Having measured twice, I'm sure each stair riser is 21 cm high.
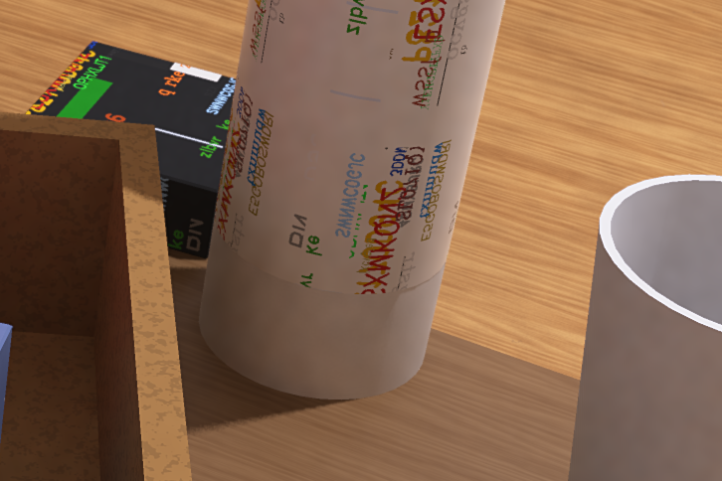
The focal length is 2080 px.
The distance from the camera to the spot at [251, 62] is 62.3 cm.
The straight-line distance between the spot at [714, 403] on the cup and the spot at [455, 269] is 21.7 cm.
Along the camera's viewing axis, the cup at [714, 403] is 53.8 cm out.
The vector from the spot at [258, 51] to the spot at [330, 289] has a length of 7.7 cm.
